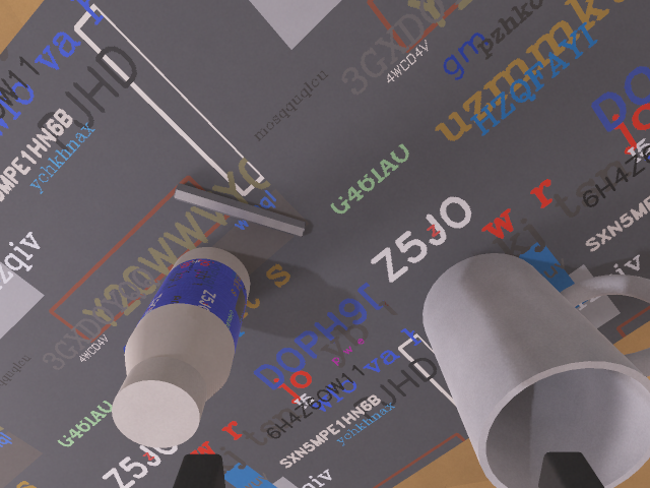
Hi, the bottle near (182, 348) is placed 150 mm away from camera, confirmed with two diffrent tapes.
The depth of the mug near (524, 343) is 157 mm.
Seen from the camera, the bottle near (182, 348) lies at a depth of 150 mm.
